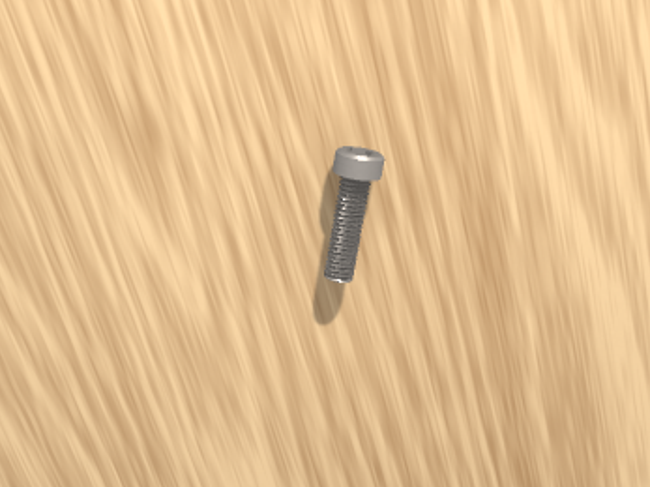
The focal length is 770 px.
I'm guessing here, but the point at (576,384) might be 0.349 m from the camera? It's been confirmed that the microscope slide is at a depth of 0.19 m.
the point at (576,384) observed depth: 0.171 m
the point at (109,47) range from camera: 0.139 m
